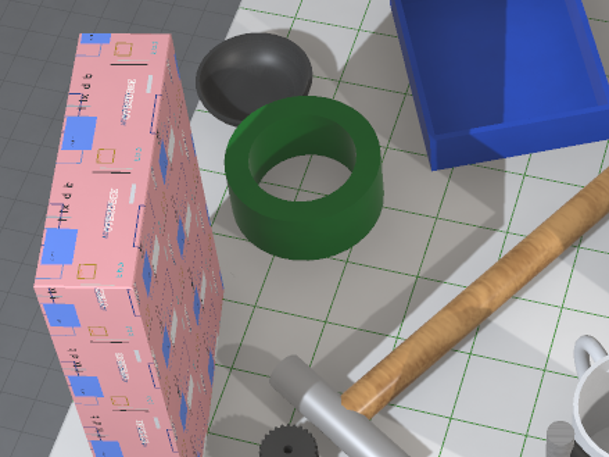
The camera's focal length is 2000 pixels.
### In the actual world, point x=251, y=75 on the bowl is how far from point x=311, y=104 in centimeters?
9.3

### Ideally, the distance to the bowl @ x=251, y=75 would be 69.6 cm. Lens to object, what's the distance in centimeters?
150.5

